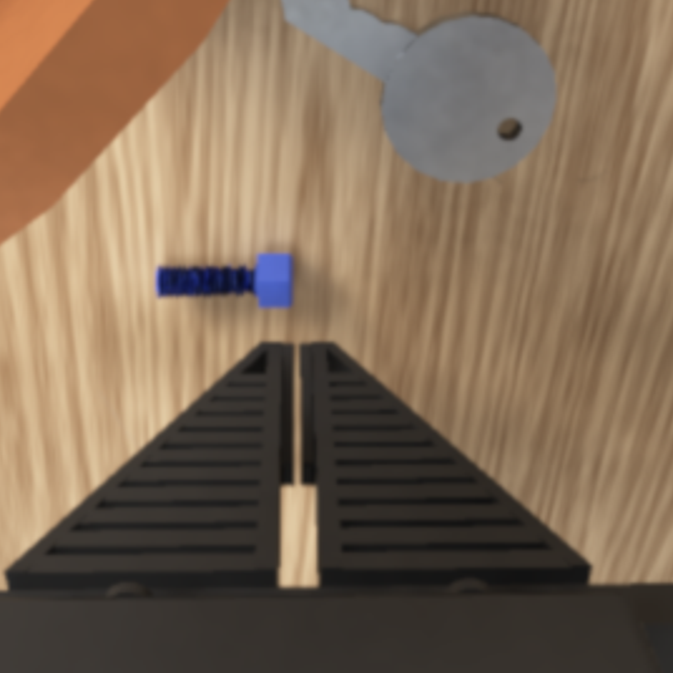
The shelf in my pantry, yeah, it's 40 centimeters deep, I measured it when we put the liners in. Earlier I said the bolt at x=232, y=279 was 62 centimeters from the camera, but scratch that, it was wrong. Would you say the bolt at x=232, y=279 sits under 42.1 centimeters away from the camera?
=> Yes
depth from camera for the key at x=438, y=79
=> The camera sees the key at x=438, y=79 at a depth of 13.7 centimeters.
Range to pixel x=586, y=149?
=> Along the camera's viewing axis, pixel x=586, y=149 is 14.9 centimeters out.
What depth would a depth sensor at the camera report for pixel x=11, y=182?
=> The distance from the camera to pixel x=11, y=182 is 2.6 centimeters.
